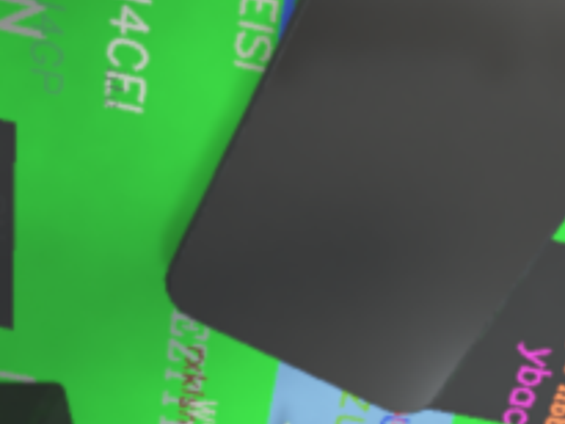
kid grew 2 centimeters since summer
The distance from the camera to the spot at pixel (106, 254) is 23 centimeters.
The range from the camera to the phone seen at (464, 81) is 19 centimeters.
